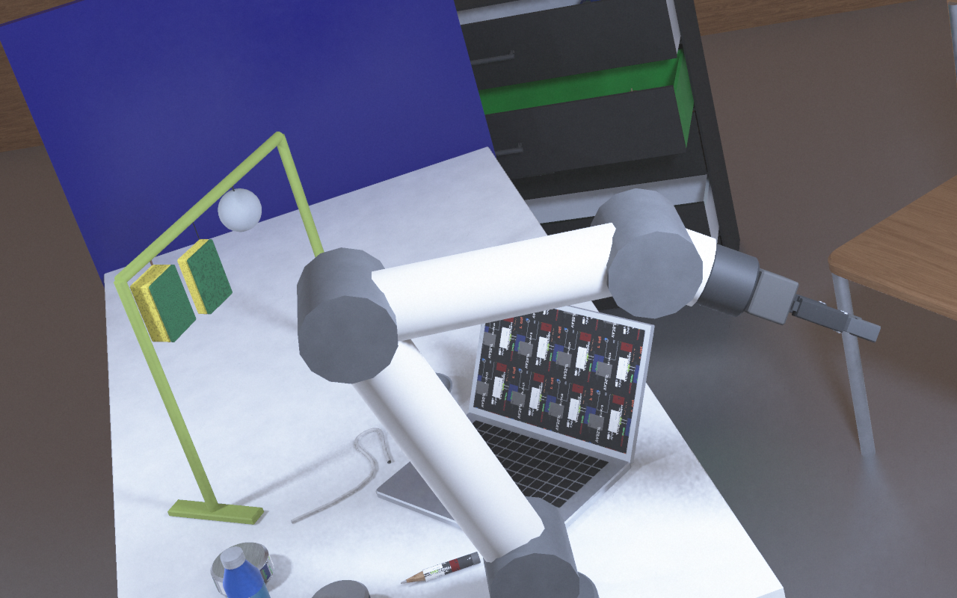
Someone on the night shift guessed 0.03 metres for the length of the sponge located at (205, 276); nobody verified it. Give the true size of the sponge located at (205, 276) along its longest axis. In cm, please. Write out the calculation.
Distance from the camera ≈ 234.5 cm
Edge pixels: (193, 245), (217, 307)
Span in the image = √((217 - 193)² + (307 - 245)²) = 66 px
Focal length ≈ 1590 px
Actual span = distance from the camera · span in the image / focal length = 234.5 · 66 / 1590 = 9.7 cm
